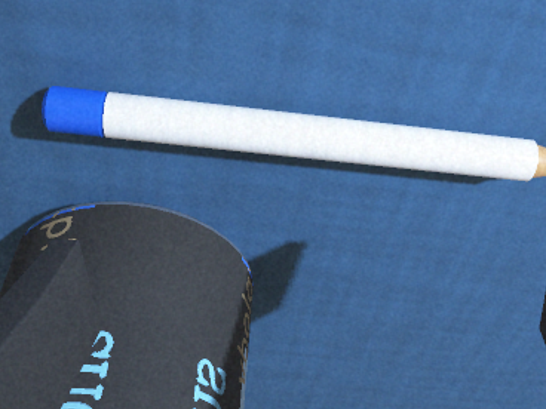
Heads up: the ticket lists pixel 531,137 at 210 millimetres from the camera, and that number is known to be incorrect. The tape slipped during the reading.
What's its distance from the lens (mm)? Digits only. 160
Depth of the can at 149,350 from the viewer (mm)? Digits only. 152
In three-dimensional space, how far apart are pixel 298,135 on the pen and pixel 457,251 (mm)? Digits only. 69
